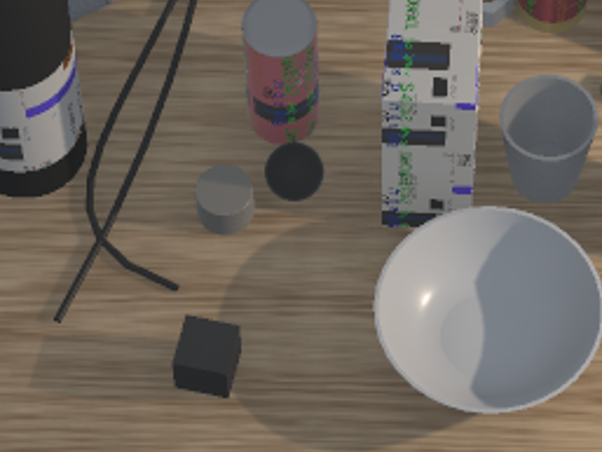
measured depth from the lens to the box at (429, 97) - 2.6m
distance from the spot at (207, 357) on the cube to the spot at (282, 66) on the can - 0.2m
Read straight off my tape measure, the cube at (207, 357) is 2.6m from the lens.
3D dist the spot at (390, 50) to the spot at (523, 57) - 0.2m
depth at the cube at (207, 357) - 2.6m
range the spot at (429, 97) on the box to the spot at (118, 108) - 0.3m
